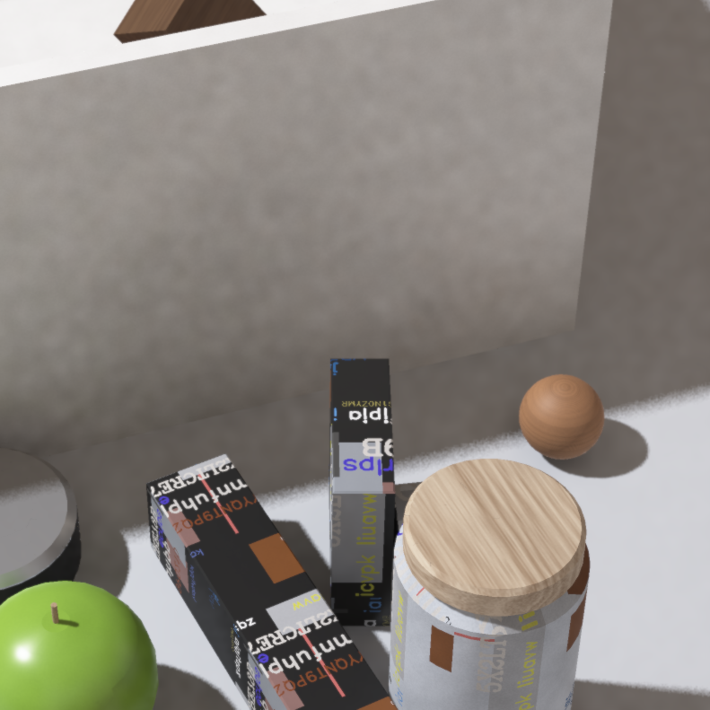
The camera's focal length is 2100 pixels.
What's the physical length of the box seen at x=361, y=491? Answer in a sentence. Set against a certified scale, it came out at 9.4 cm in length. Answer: It's 9.4 cm long.
